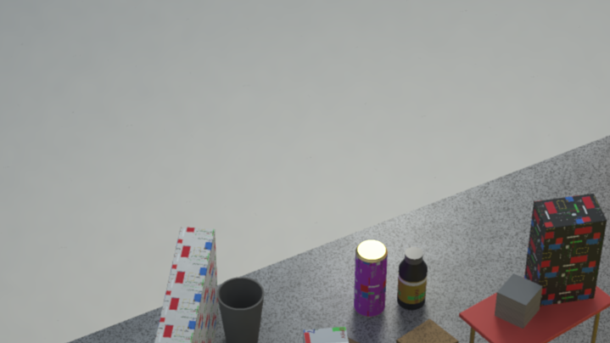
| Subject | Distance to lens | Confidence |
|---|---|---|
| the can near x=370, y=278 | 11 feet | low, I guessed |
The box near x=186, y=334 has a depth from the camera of 9 feet.
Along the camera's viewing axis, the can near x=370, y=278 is 10 feet out.
